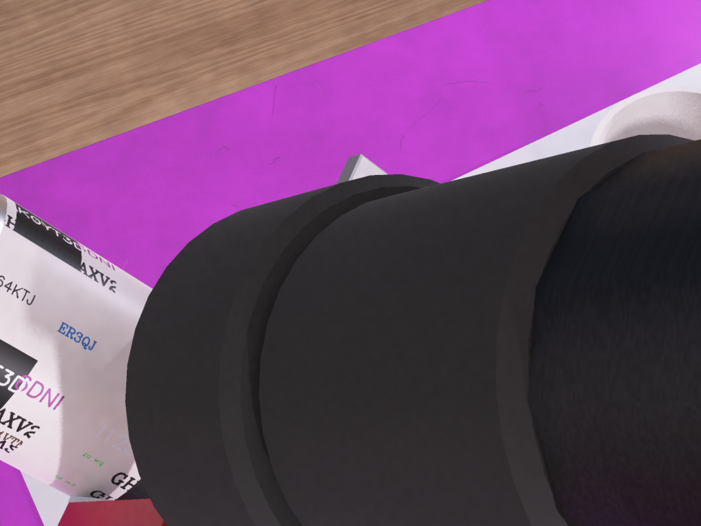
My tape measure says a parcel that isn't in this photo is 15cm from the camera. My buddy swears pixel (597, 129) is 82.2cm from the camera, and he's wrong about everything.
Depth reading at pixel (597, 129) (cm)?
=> 59.1
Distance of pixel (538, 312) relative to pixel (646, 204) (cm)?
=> 2
